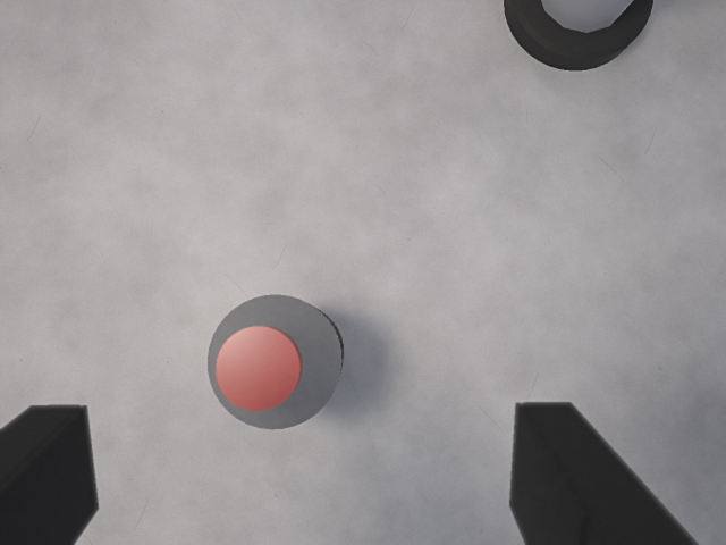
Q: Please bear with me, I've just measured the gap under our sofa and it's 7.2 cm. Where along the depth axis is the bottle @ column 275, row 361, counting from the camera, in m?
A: Looks like 0.216 meters.
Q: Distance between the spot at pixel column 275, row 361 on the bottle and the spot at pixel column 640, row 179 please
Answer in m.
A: Roughly 0.281 meters.
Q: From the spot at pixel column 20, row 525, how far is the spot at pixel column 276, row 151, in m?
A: approx 0.314 meters
